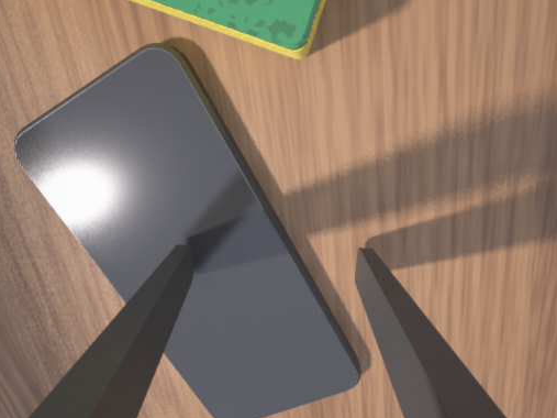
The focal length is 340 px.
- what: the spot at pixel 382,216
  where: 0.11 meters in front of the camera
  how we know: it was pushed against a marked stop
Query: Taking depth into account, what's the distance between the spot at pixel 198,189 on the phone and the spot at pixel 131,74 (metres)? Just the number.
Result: 0.037
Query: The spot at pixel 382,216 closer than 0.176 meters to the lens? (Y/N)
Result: Y
